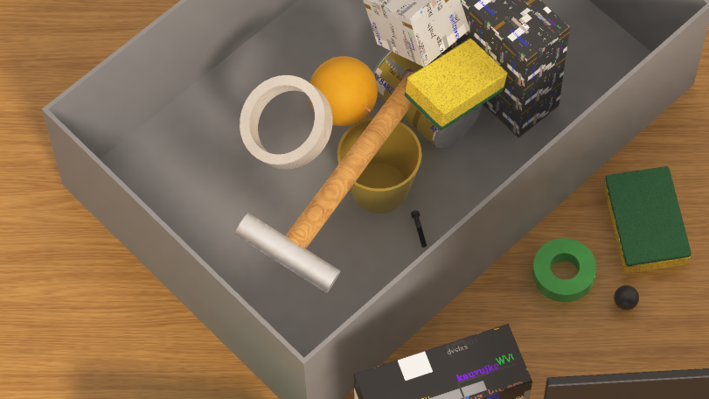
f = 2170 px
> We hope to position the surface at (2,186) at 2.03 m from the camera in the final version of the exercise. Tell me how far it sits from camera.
2.41 m
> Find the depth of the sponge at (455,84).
2.31 m
